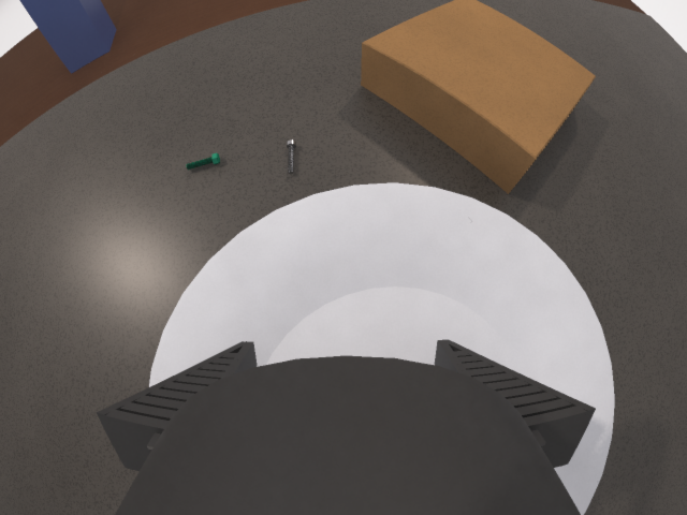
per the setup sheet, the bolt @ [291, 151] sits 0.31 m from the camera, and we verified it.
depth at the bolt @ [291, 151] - 0.31 m
